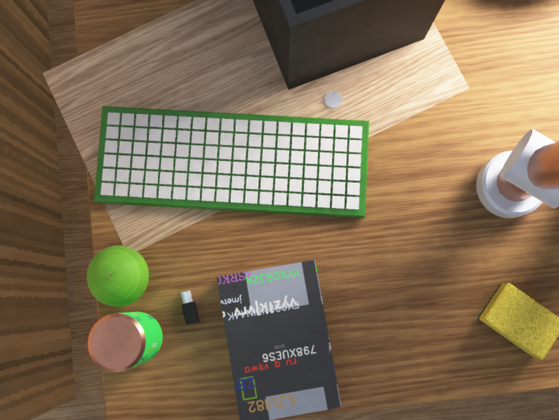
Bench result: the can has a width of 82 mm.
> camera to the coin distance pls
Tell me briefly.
The camera is 1227 mm from the coin.
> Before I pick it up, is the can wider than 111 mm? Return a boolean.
false
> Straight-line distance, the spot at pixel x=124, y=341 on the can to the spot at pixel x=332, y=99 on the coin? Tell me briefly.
It comes to 537 mm.
